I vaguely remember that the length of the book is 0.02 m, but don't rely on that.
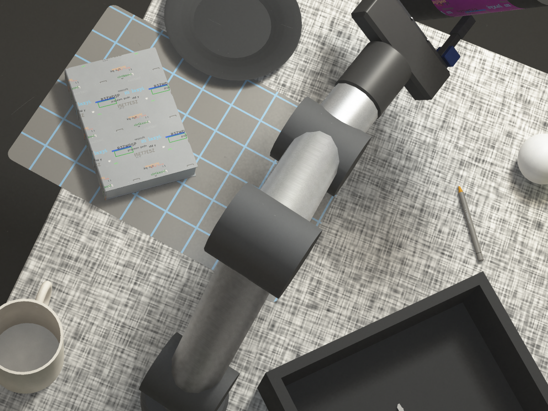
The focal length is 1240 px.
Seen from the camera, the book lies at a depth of 1.57 m.
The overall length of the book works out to 0.18 m.
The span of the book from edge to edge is 0.12 m.
